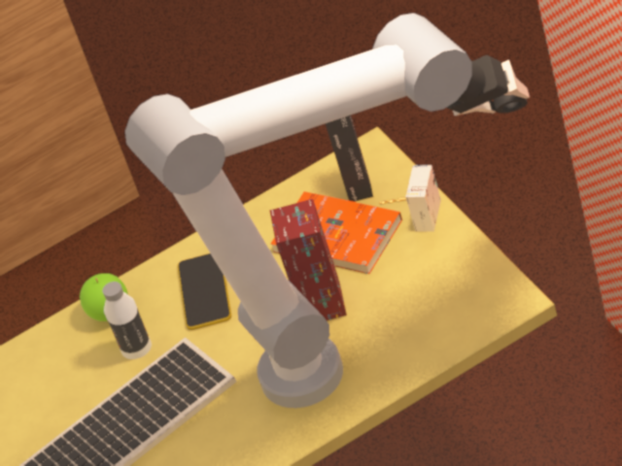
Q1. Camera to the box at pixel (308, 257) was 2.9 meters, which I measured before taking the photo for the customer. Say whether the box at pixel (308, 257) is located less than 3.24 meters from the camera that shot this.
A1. Yes

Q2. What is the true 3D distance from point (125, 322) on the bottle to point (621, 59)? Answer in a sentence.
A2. The distance from point (125, 322) on the bottle to point (621, 59) is 0.67 meters.

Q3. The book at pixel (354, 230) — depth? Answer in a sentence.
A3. Relative to the camera, the book at pixel (354, 230) sits at a depth of 3.05 meters.

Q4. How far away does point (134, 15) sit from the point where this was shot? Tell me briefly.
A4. The depth at point (134, 15) is 4.35 meters.

